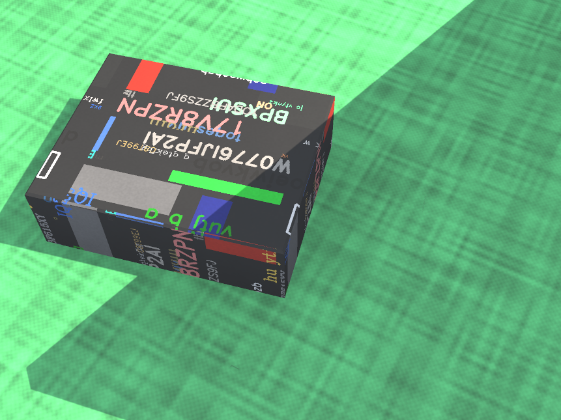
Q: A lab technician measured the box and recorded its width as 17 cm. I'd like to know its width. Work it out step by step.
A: True size: about 17.0 cm (as stated)
There's nothing to calculate: the width is 17.0 cm.
